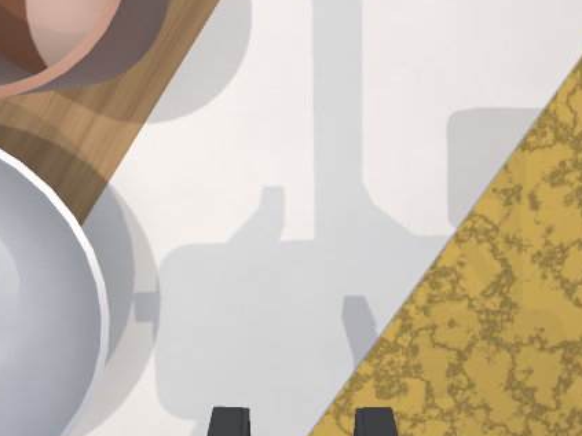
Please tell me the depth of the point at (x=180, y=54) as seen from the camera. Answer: About 10.1 inches.
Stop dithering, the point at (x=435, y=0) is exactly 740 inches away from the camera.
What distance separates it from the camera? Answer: I think there's been a mix-up: it looks like 10.3 inches, not 740 inches.
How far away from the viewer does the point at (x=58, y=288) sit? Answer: About 10.4 inches.
